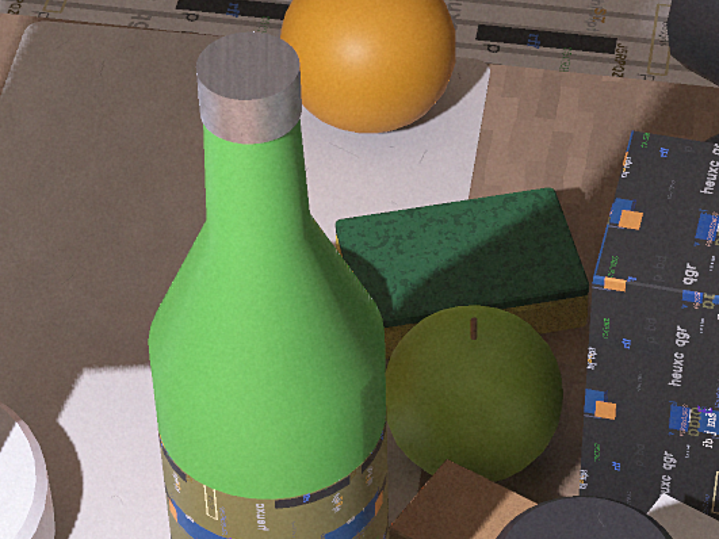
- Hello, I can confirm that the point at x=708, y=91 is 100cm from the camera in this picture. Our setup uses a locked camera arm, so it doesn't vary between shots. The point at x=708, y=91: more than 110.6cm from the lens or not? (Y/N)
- N
